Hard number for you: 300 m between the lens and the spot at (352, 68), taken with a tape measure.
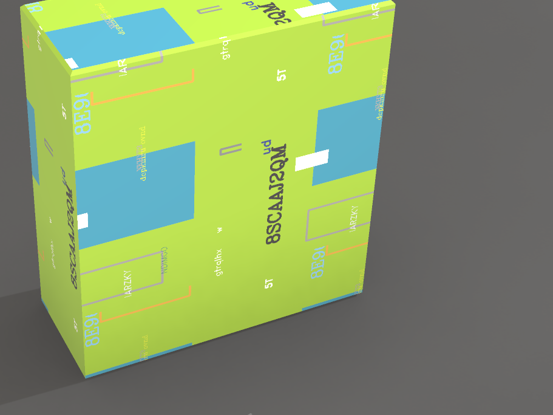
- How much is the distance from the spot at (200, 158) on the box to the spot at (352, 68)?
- 40 mm
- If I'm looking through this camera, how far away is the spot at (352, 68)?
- Roughly 305 mm. The 300 m figure must have the wrong number or unit.
